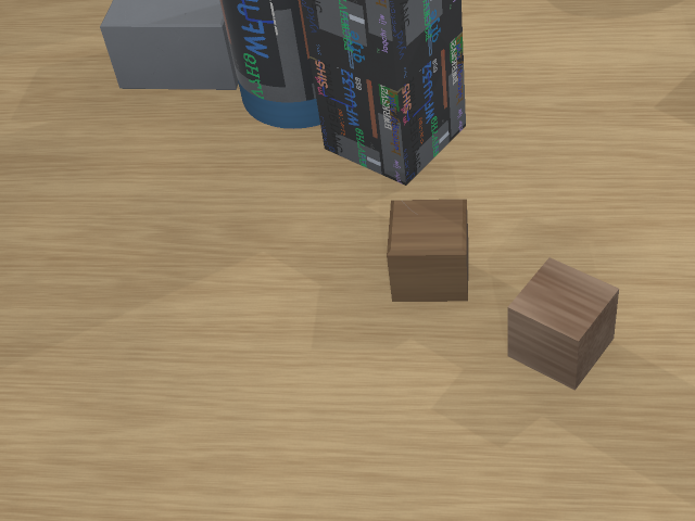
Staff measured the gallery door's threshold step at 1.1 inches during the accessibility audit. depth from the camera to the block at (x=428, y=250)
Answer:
15.6 inches.
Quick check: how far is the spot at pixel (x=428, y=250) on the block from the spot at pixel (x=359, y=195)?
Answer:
2.8 inches.
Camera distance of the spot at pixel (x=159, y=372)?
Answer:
16.1 inches.
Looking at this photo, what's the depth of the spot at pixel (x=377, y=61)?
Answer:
16.6 inches.
